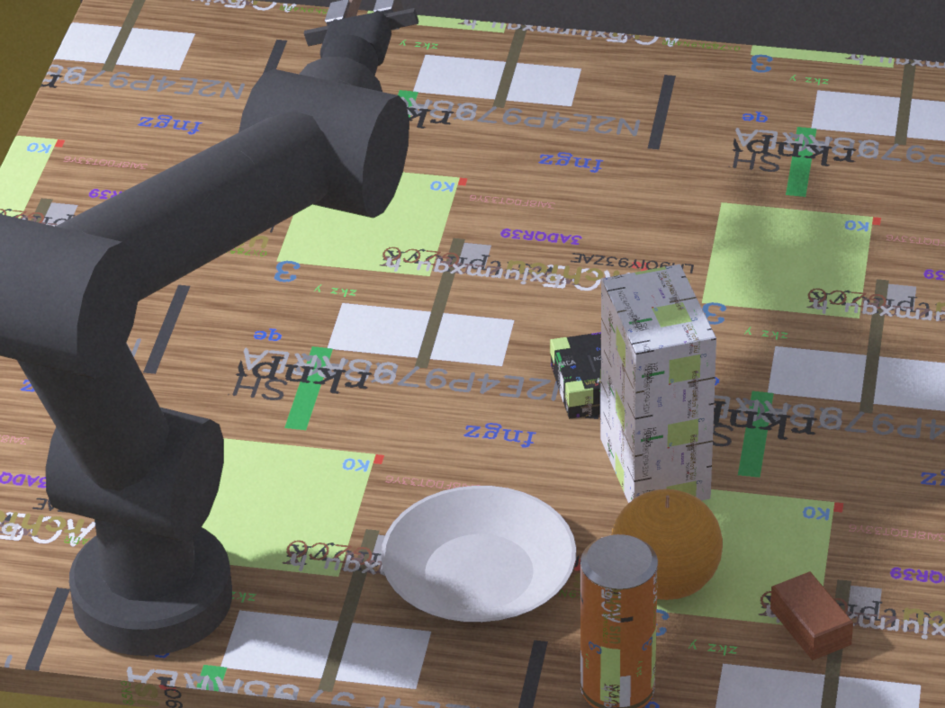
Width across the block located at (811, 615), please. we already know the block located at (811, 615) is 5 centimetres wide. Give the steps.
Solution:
True size = 5.0 cm (from the question)
So the width is 5.0 cm.
